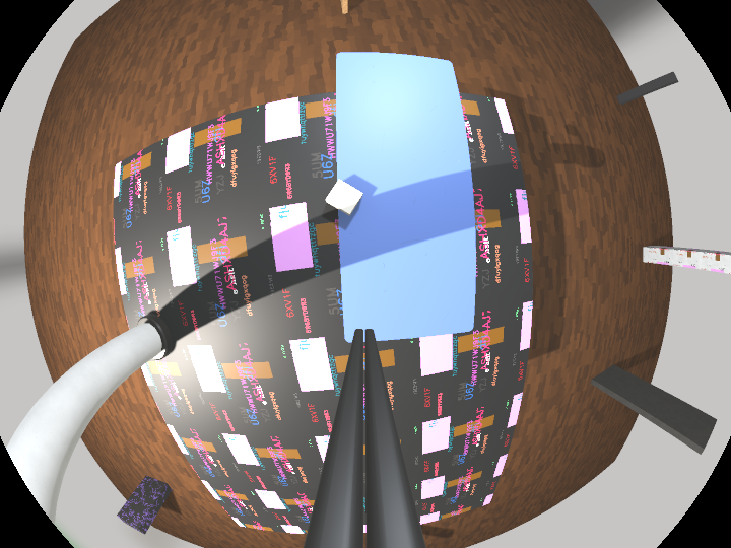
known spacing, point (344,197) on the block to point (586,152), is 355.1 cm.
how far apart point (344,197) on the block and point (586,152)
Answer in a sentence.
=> In the real scene, point (344,197) on the block and point (586,152) are separated by 355.1 cm, point to point.
